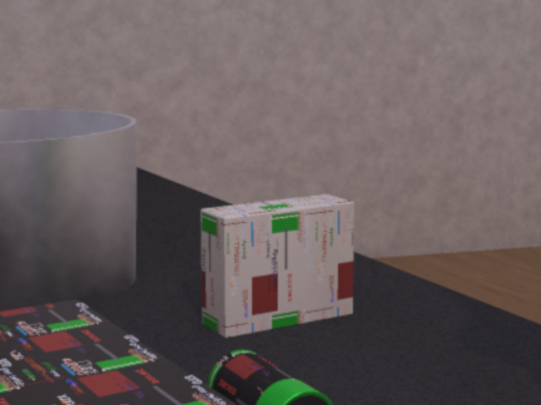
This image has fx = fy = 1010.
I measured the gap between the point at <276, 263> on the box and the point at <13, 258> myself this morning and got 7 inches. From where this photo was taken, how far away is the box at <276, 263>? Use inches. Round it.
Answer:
Approx. 26 inches
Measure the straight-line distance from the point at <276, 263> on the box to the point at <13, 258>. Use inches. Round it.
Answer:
7 inches
